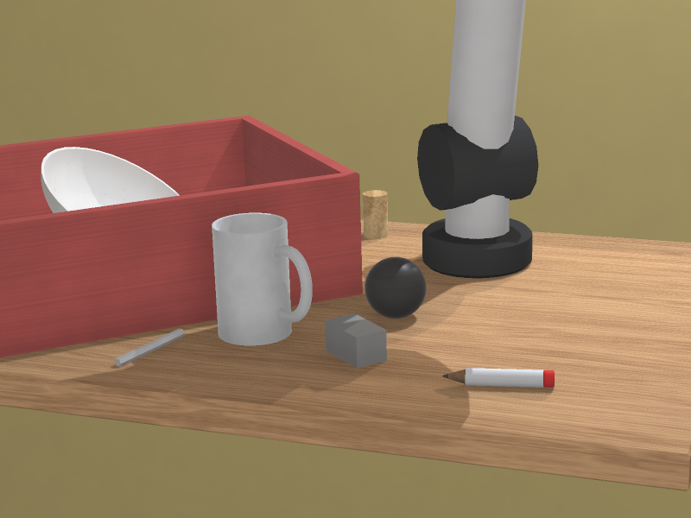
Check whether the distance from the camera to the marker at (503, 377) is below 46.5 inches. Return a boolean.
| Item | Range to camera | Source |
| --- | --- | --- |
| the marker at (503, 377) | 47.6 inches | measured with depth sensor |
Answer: false
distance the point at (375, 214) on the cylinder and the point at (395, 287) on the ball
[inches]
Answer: Straight line: 11 inches.
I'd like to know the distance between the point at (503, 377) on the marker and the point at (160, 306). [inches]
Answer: Straight line: 13.7 inches.
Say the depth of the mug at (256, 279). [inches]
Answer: It's 51.4 inches away.
